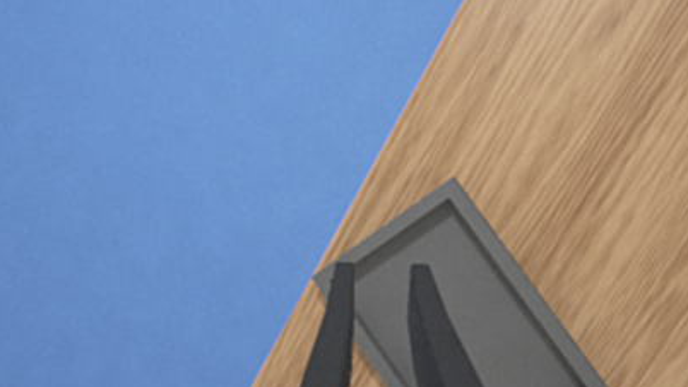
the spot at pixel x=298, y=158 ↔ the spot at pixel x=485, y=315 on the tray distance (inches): 35
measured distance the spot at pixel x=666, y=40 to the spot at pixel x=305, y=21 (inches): 37
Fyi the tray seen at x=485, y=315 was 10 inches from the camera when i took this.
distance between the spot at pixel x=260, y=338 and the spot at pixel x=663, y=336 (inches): 39
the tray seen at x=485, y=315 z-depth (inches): 10
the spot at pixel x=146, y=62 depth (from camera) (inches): 46
